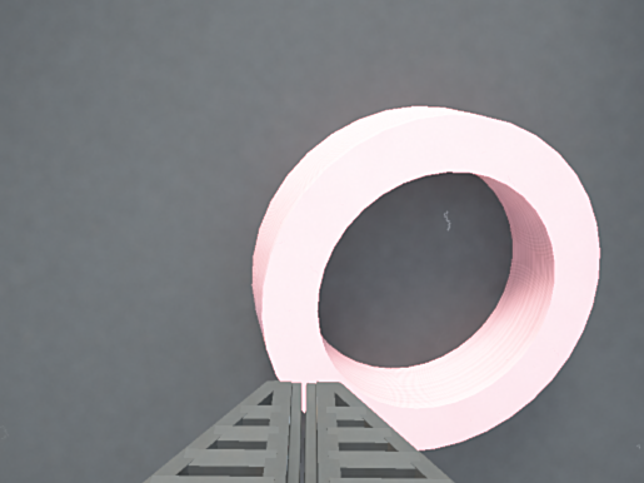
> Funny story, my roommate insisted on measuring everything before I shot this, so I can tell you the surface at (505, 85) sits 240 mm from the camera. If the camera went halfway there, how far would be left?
That would be 120 mm.
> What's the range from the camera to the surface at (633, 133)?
The surface at (633, 133) sits 262 mm from the camera.
